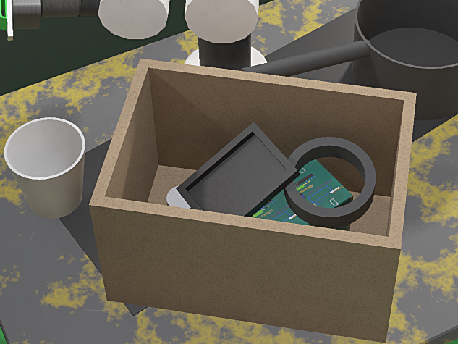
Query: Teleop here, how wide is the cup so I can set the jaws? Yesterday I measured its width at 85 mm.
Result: 85 mm
